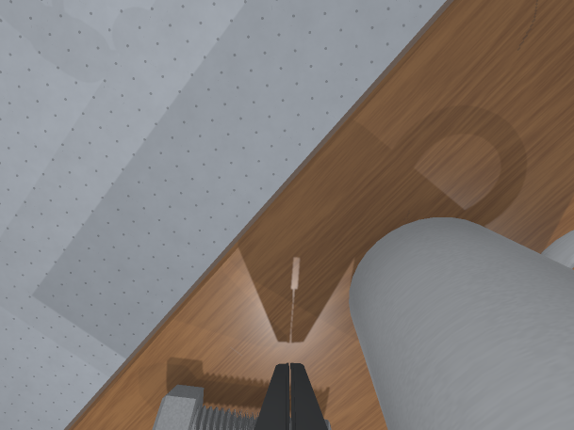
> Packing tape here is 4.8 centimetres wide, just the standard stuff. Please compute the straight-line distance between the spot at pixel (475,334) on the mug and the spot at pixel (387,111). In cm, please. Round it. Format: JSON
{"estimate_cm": 9}
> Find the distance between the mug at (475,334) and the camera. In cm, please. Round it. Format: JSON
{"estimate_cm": 7}
